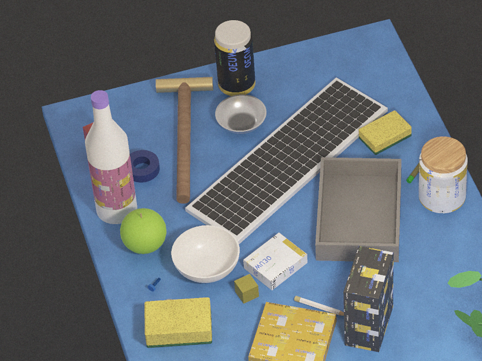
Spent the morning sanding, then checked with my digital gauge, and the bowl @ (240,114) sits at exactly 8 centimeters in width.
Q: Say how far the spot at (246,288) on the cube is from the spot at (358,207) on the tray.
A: roughly 24 centimeters
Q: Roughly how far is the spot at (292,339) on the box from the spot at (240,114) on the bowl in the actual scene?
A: roughly 47 centimeters
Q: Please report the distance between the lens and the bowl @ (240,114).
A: roughly 318 centimeters
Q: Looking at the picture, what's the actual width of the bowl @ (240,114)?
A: 8 centimeters
